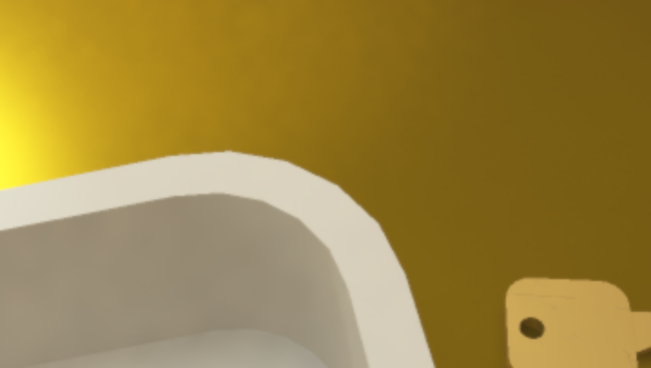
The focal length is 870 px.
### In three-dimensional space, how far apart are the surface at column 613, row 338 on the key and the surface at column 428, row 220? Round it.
4 cm.

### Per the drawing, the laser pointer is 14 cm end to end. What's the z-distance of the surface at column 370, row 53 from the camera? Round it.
19 cm.

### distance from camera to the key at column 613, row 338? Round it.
14 cm.

